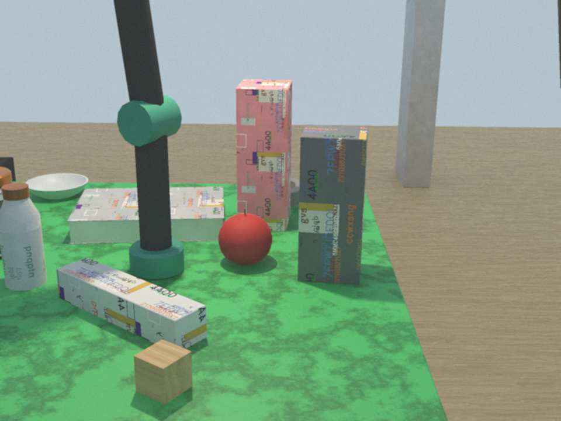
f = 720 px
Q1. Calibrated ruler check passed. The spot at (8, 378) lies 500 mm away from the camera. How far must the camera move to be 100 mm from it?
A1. That would be 400 mm.

